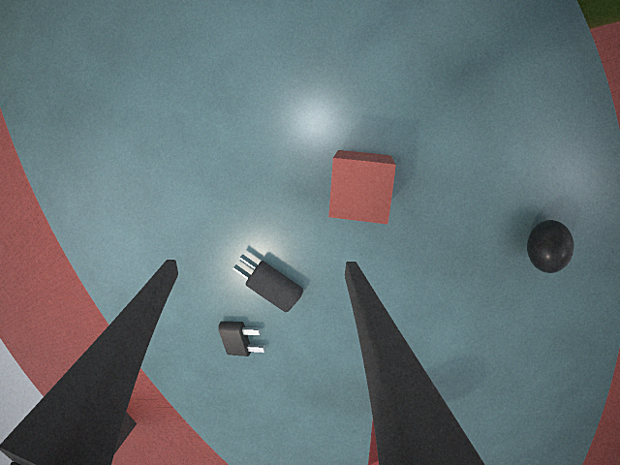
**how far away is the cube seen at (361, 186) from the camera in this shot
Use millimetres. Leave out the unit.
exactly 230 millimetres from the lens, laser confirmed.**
230

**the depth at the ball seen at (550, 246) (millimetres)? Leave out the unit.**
220

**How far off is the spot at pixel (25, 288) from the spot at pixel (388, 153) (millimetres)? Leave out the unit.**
3398

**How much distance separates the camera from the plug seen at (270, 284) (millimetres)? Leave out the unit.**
306

